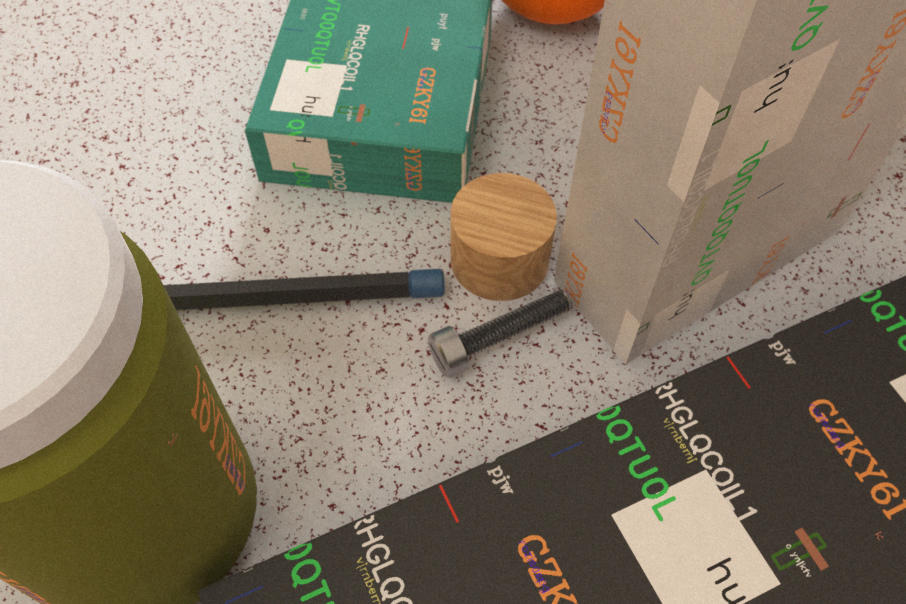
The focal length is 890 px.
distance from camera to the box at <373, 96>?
It's about 307 millimetres away.
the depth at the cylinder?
279 millimetres or so.
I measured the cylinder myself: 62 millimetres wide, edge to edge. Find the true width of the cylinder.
62 millimetres wide.
